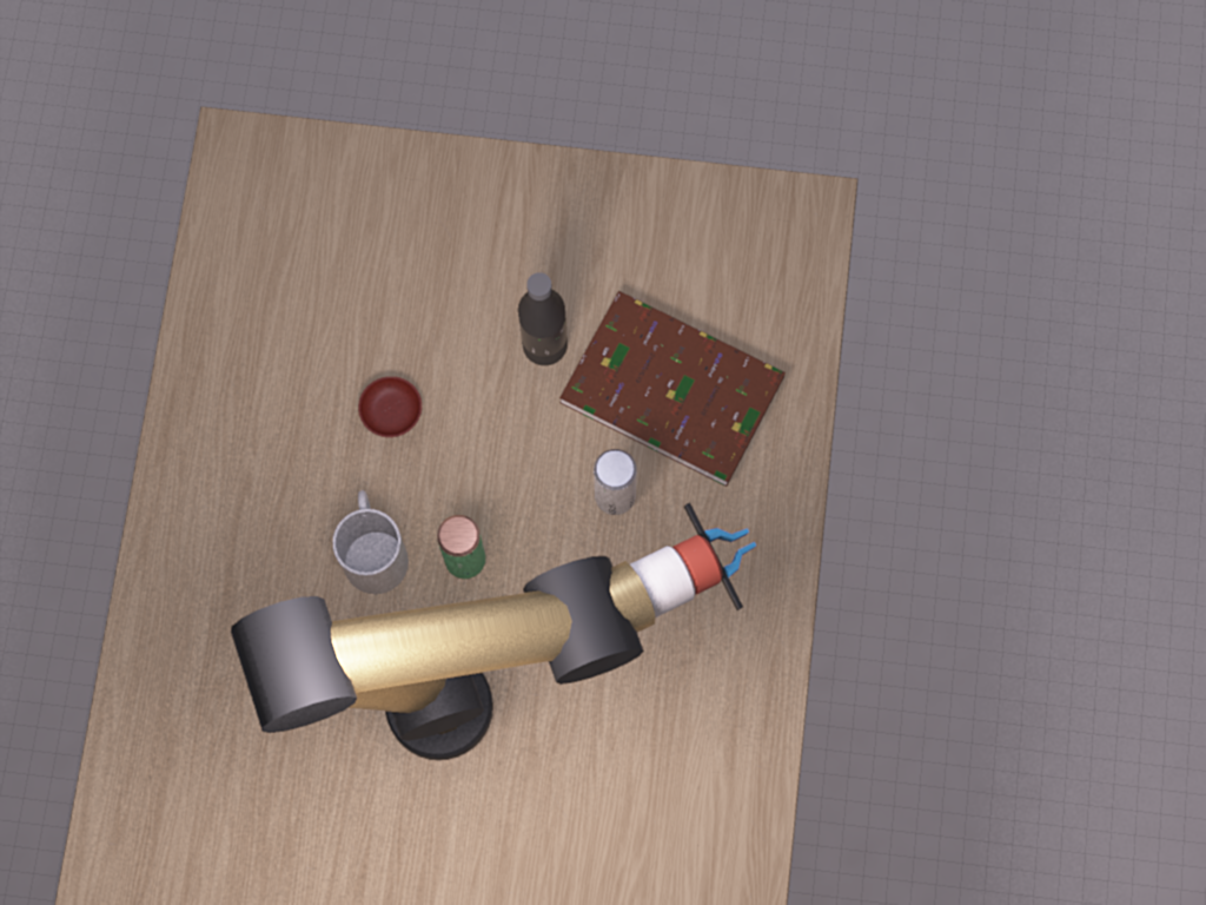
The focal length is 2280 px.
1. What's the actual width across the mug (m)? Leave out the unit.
0.11
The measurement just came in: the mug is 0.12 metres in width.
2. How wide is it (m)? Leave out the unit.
0.12
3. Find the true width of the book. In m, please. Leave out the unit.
0.19
